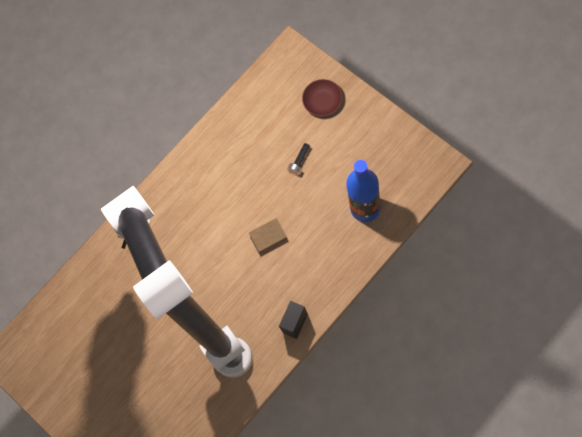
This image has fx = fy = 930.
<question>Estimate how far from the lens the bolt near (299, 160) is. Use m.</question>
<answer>2.38 meters from the camera.</answer>
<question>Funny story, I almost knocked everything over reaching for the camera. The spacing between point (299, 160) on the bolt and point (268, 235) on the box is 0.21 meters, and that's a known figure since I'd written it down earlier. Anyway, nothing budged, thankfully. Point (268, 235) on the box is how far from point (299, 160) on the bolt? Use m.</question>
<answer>You said it's 0.21 meters.</answer>
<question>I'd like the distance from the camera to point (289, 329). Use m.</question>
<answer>That's 2.17 meters.</answer>
